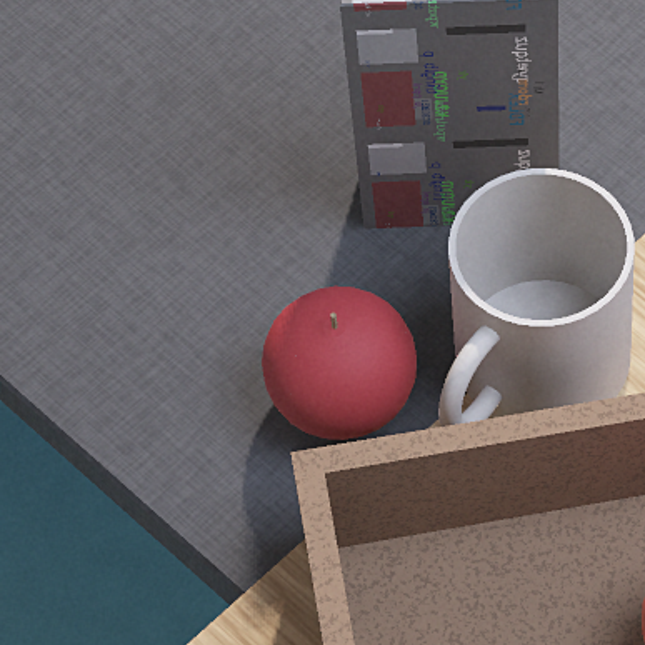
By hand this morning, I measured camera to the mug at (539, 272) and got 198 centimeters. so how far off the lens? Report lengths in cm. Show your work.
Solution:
Depth = 198.0 cm (your figure)
Answer: 198.0 cm
